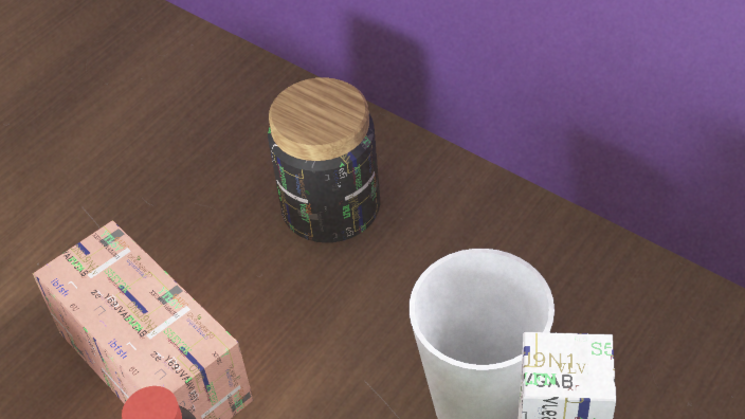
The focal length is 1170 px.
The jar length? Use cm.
about 11.6 cm
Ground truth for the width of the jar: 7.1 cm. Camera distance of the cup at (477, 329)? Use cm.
about 76.6 cm
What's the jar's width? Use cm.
7.1 cm
